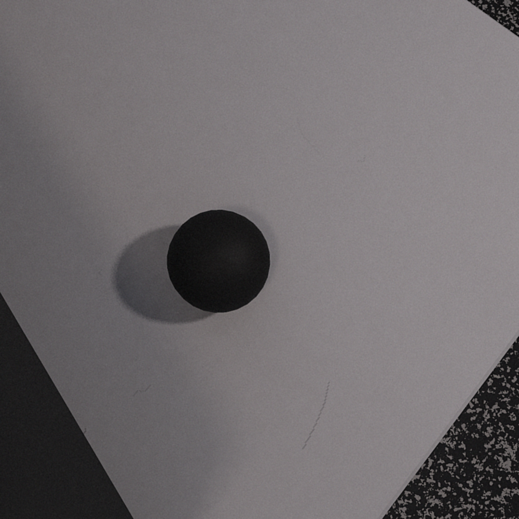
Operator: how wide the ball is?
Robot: 1.5 inches
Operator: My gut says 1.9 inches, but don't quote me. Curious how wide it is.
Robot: 1.5 inches
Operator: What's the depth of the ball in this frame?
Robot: 9 inches
